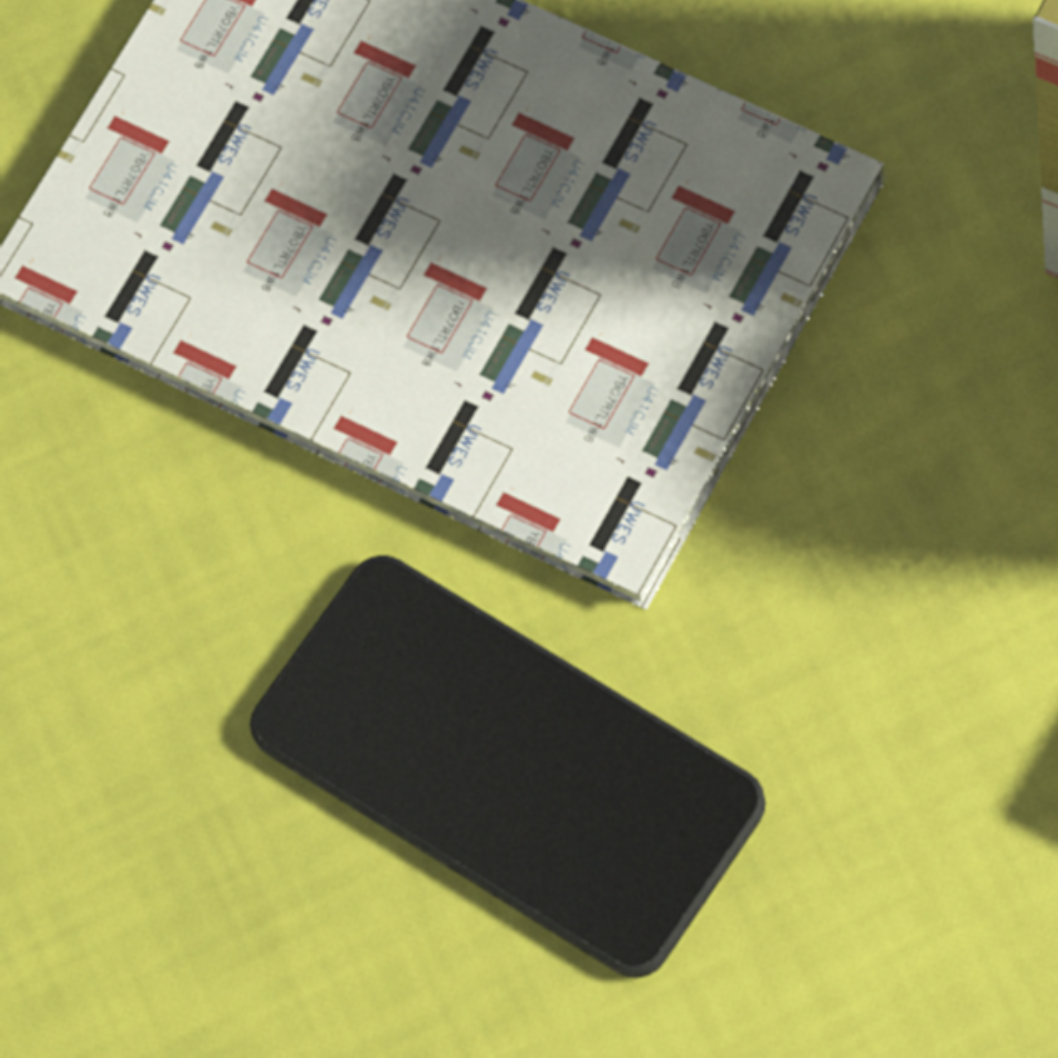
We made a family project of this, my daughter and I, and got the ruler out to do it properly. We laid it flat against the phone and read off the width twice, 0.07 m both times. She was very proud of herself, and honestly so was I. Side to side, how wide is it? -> 0.07 m
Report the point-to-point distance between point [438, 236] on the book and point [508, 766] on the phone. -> ~0.17 m
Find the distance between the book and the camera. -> ~1.61 m
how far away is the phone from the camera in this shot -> ~1.55 m
